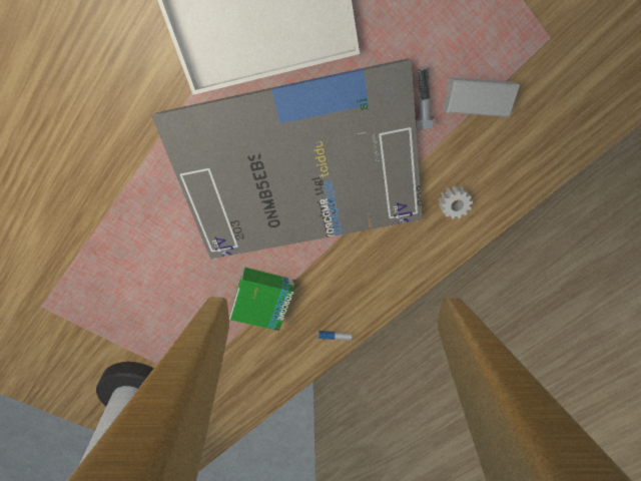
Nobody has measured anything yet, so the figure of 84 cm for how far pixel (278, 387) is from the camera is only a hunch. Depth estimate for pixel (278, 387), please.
approx. 59.2 cm
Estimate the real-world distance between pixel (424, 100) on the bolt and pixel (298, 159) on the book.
approx. 12.8 cm
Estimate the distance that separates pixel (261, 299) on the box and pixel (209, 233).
approx. 9.6 cm
